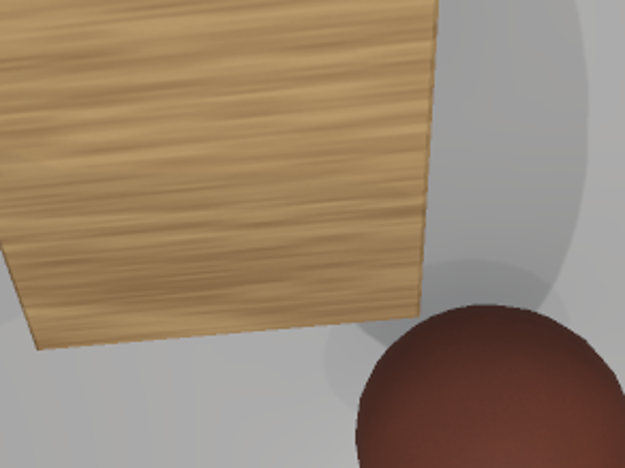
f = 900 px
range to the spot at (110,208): 113 millimeters
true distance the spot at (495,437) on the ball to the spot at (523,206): 51 millimeters
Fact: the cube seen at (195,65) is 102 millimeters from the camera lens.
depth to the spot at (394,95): 107 millimeters
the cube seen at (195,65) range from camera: 102 millimeters
